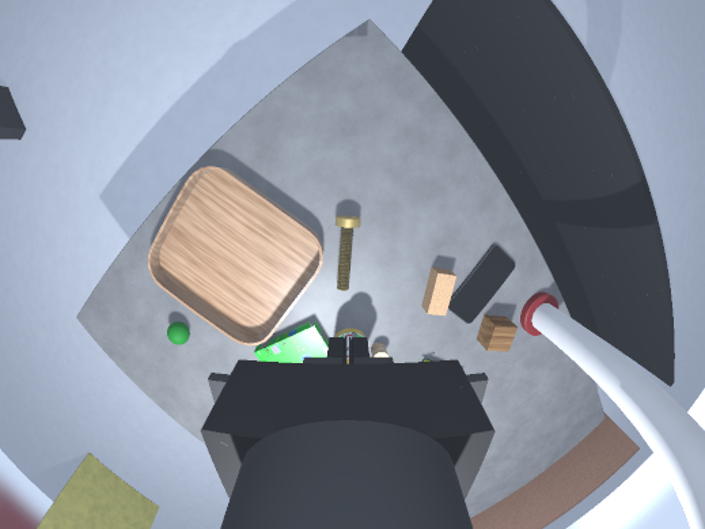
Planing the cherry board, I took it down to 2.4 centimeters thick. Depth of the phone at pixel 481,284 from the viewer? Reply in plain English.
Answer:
Roughly 52.7 centimeters.
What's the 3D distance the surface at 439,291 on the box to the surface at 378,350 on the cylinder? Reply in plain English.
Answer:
roughly 14.3 centimeters
